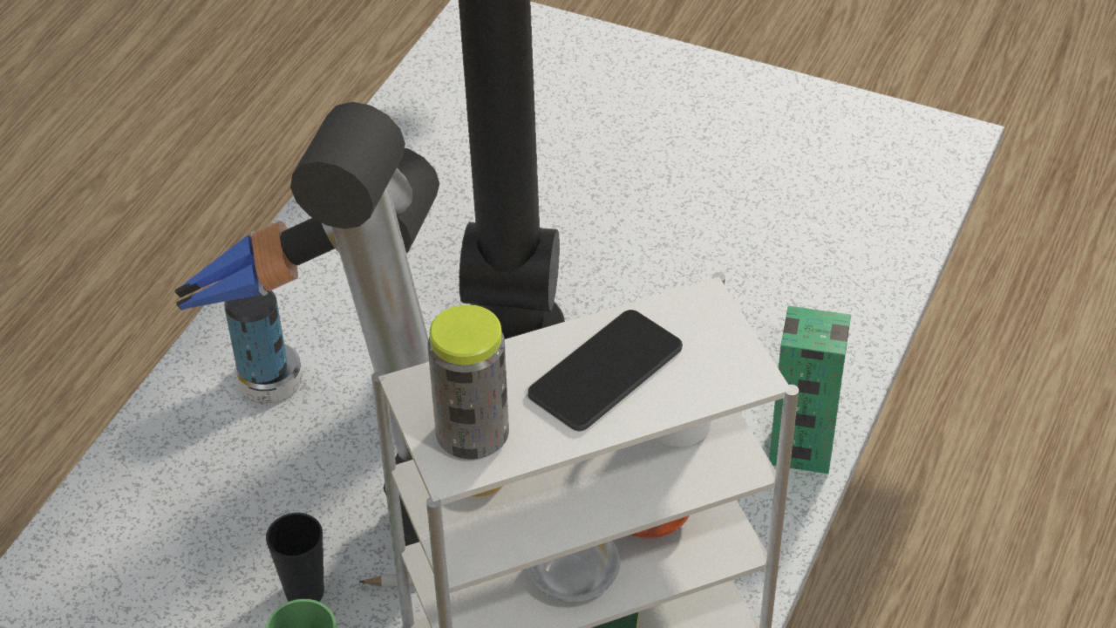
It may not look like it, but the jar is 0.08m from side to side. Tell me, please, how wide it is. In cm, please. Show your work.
Physical span: about 8.0 cm (as stated)
Answer: 8.0 cm
